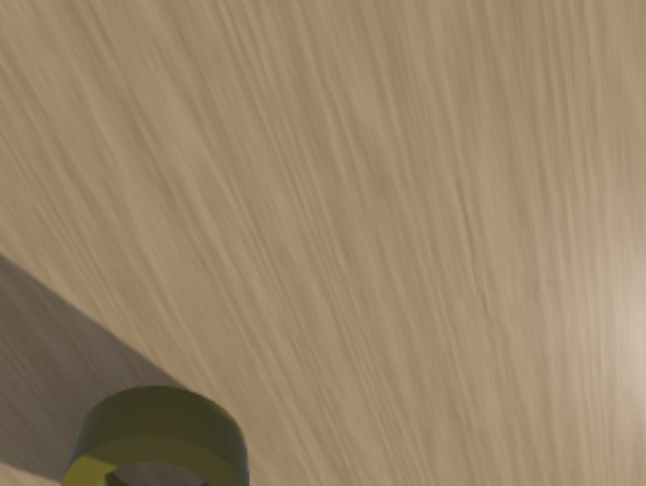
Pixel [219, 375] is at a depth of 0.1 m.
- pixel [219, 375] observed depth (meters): 0.1
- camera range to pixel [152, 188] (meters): 0.085
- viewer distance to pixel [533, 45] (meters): 0.089
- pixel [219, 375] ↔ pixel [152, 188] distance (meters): 0.037
